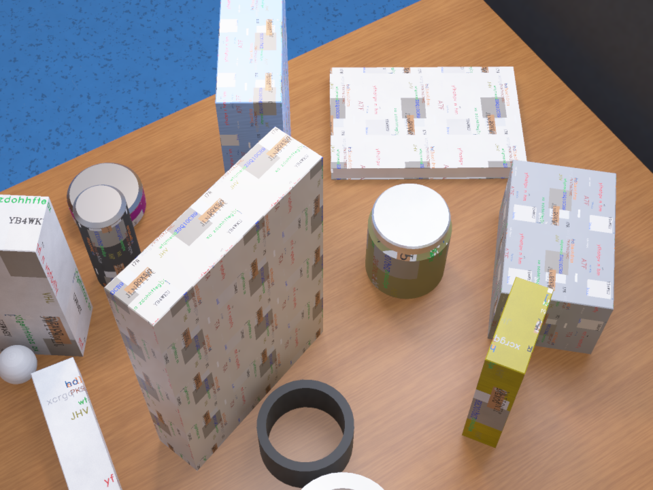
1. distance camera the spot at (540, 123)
123 cm
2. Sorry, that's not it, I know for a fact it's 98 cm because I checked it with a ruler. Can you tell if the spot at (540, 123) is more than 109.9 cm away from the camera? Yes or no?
no
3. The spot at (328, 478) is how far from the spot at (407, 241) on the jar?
19.7 cm
